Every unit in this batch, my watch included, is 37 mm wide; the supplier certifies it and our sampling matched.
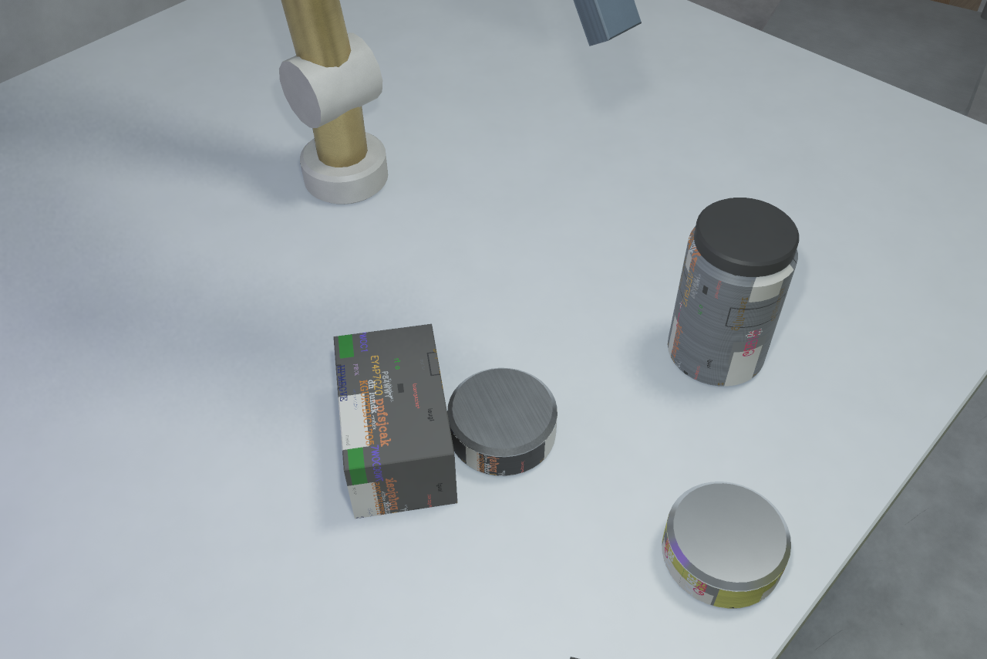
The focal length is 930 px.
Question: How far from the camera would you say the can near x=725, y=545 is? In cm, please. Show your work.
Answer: Real span: about 8.2 cm
Opposite edges: (668, 518), (783, 571)
Apparent span = sqrt((783 - 668)^2 + (571 - 518)^2) = 127 px
Distance = focal length * real span / apparent span = 930 * 8.2 / 127 = 60.0 cm
